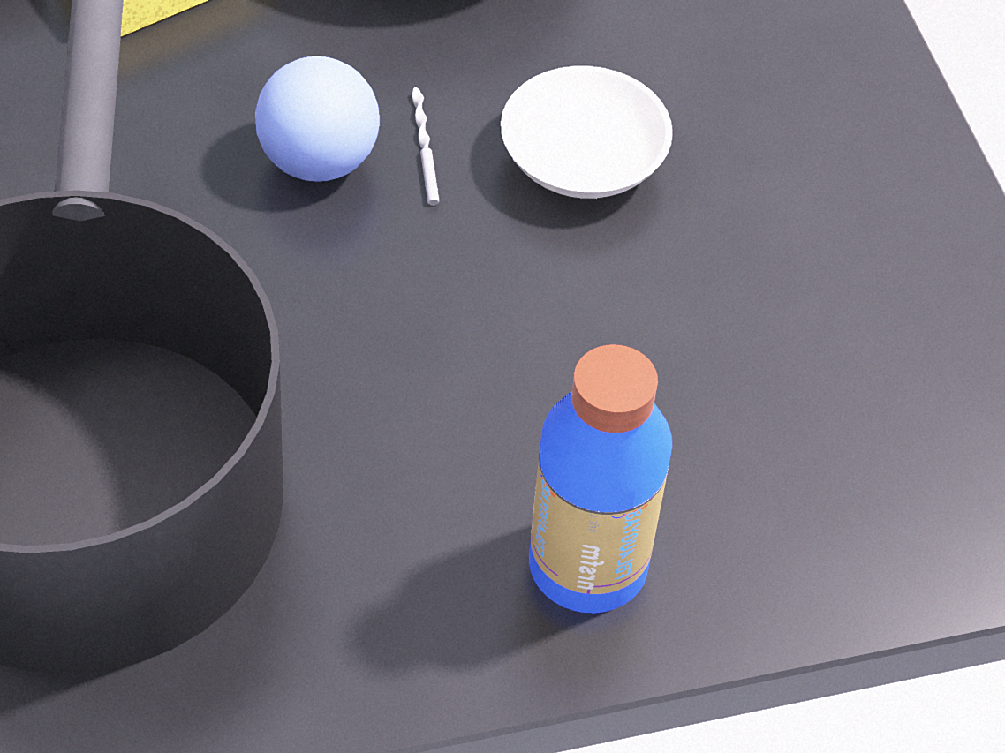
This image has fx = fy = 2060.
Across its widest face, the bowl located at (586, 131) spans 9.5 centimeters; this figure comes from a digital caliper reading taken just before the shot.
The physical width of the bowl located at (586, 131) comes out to 9.5 centimeters.
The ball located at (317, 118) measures 6.7 centimeters across.
